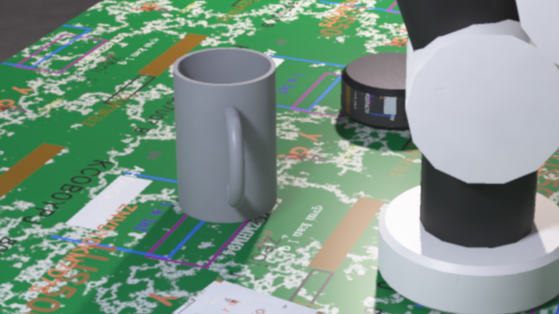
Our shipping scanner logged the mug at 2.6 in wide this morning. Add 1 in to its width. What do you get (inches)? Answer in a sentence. Going by the figure you gave, it's 3.6 in.
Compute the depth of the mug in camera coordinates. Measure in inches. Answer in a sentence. The distance between the lens and the mug is 35.5 in.
